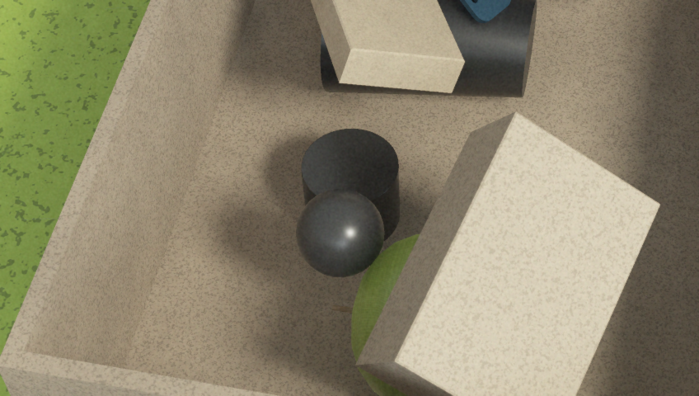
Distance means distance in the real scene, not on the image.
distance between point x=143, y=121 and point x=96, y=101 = 0.14 m
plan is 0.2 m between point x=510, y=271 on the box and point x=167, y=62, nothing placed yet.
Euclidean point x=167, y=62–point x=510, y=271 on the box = 0.22 m
